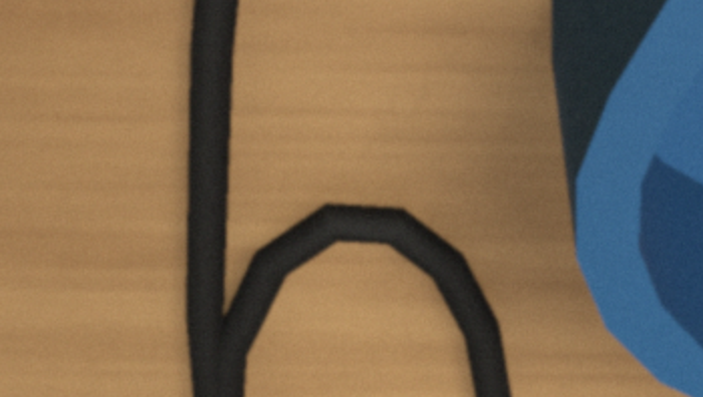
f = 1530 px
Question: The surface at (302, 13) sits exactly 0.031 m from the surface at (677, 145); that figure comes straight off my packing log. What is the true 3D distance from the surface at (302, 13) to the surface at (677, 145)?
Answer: 0.031 m

